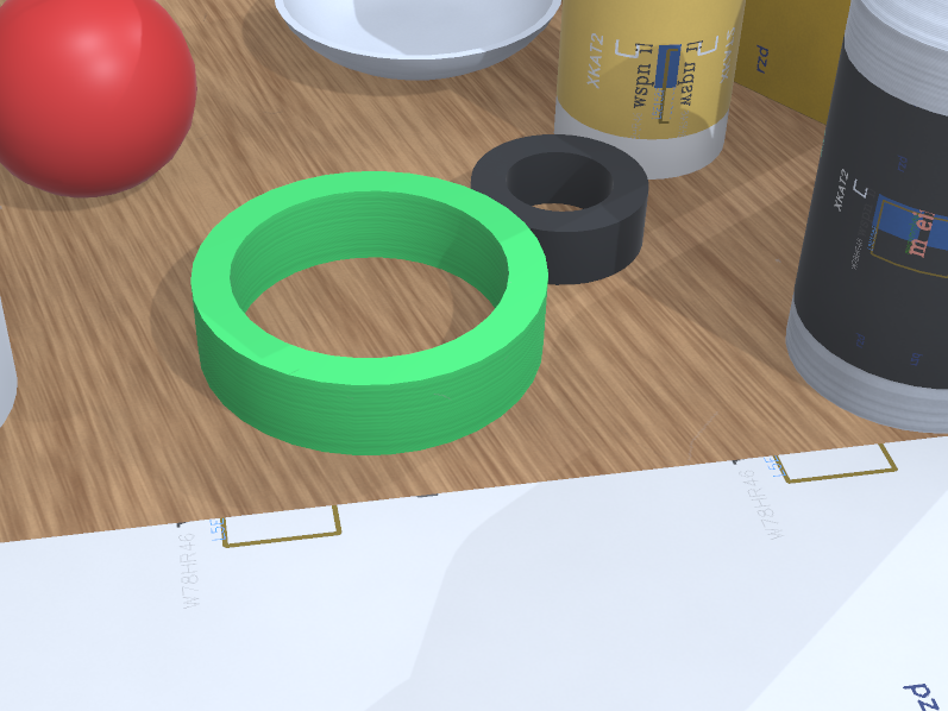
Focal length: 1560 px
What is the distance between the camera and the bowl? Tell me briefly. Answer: Its depth is about 0.588 m.
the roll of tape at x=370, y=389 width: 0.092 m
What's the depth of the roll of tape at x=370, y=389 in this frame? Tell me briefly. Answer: It's 0.386 m away.
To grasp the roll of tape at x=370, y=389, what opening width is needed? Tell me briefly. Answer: I'll go with the given 0.092 m.
